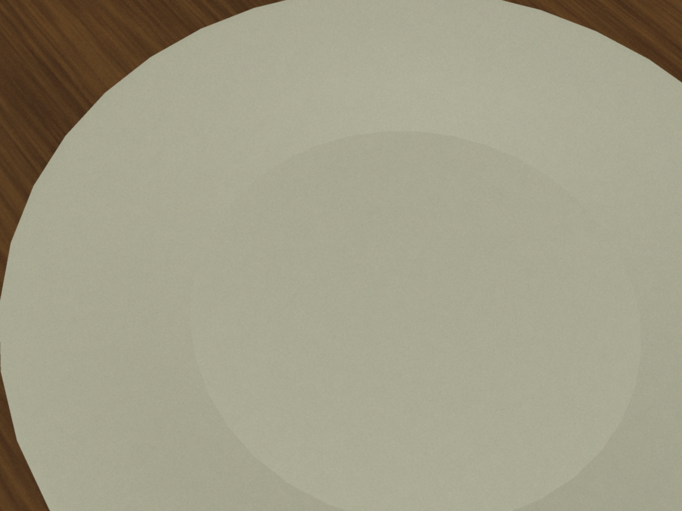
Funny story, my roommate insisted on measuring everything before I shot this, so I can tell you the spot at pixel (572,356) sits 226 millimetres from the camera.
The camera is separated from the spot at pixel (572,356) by 226 millimetres.
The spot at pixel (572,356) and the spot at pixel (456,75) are 87 millimetres apart.
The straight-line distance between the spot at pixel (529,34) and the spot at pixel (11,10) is 152 millimetres.
